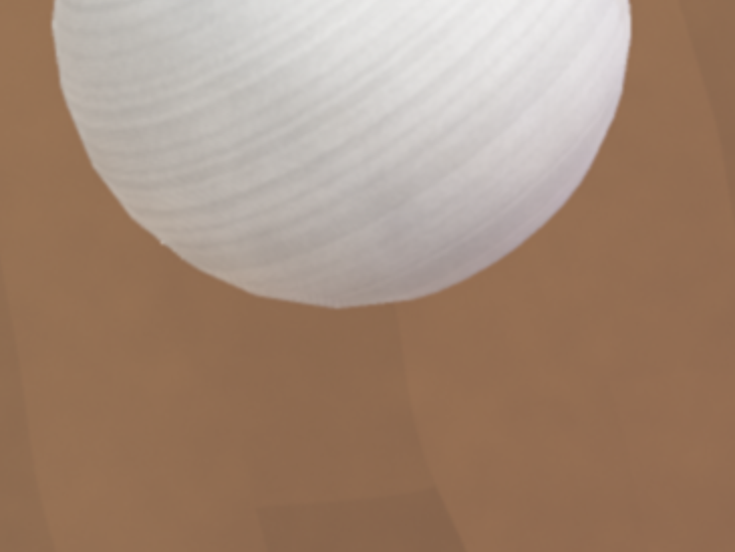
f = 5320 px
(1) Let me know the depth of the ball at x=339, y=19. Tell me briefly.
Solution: The ball at x=339, y=19 sits about 0.582m away.
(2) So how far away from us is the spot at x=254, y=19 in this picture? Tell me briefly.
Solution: The spot at x=254, y=19 sits about 0.584m away.
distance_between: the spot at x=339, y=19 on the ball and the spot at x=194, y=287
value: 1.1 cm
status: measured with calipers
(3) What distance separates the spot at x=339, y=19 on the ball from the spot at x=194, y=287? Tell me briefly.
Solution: I think there's been a mix-up: it looks like 1.102m, not 1.1 cm.
